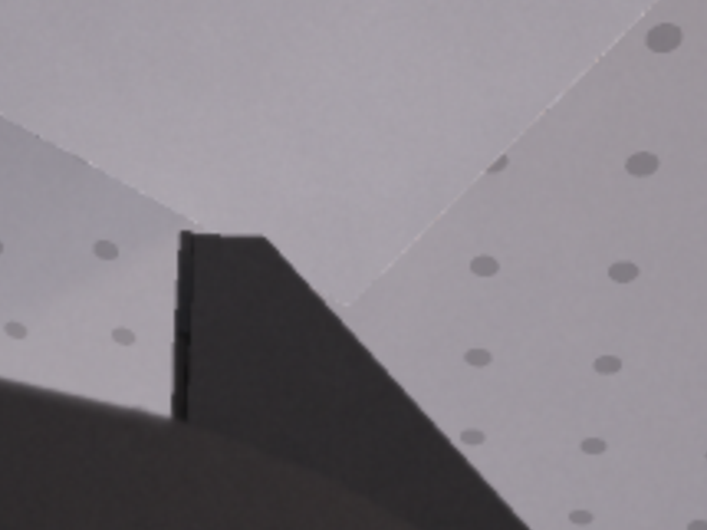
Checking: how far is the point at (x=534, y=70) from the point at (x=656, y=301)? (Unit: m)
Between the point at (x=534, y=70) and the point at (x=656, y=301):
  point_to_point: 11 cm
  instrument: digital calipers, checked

0.11

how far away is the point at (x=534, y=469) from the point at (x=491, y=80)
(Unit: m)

0.158

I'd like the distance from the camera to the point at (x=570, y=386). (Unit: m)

0.258

